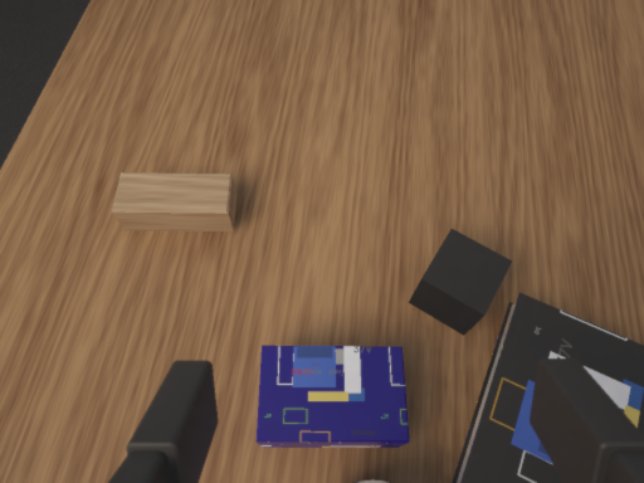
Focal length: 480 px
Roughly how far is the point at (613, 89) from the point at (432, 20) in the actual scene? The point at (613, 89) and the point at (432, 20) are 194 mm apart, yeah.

From what you told me, 194 mm.

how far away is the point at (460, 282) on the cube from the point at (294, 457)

I get 160 mm.

